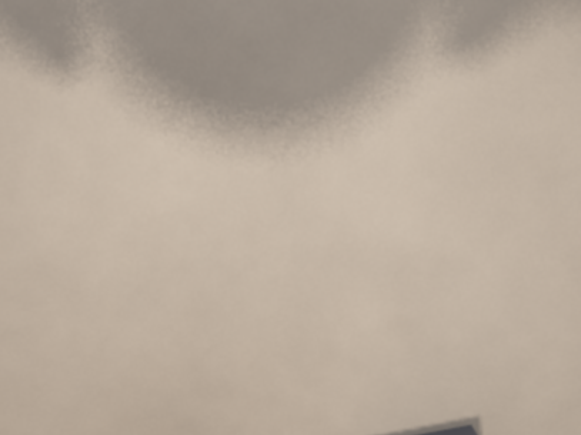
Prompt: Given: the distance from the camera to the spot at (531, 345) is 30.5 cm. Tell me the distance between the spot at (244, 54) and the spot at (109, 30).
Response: I get 4.6 cm.

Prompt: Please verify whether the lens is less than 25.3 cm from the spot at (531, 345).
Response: No

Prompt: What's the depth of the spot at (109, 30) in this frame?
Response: It's 24.7 cm away.

